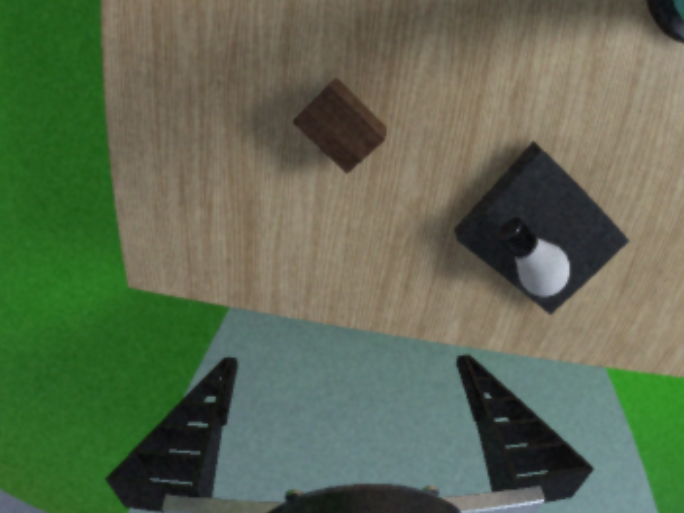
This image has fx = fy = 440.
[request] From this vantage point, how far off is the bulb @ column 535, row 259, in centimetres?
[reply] 35
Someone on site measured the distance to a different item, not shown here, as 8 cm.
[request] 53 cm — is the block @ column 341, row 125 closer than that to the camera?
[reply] yes
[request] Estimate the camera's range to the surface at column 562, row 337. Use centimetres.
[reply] 47
